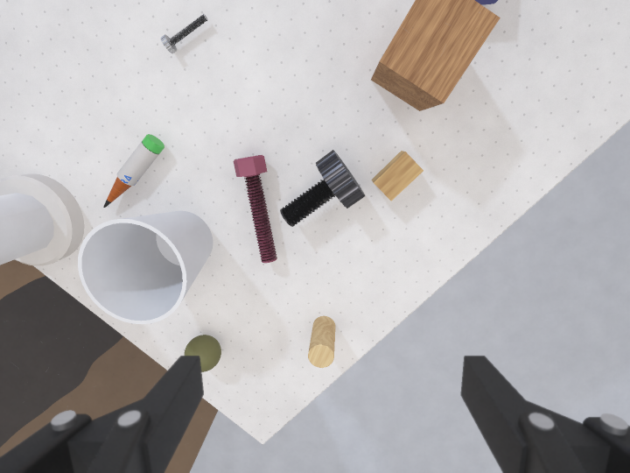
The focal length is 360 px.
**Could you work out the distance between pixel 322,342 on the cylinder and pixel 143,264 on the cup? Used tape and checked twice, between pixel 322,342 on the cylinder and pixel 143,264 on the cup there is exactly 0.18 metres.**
0.18 metres

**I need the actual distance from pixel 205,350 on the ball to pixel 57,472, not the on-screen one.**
0.29 metres

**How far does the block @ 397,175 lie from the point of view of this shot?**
0.3 metres

